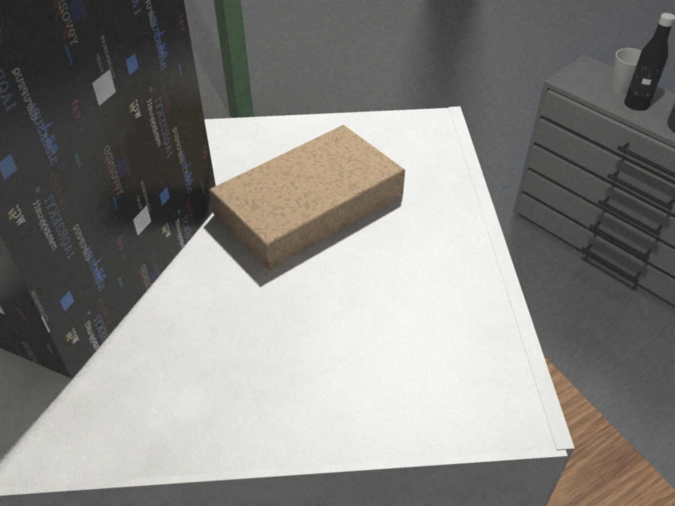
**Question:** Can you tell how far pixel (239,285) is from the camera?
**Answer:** 42.2 centimeters

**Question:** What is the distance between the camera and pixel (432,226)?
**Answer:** 45.6 centimeters

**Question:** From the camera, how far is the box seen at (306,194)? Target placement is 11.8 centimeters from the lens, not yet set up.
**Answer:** 44.3 centimeters

